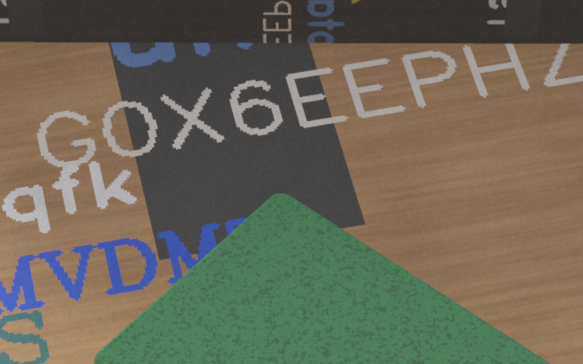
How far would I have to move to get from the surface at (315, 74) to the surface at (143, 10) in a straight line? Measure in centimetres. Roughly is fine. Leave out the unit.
5
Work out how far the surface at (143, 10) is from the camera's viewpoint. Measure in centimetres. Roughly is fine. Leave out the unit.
57
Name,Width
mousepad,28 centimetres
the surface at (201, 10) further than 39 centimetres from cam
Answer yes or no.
yes
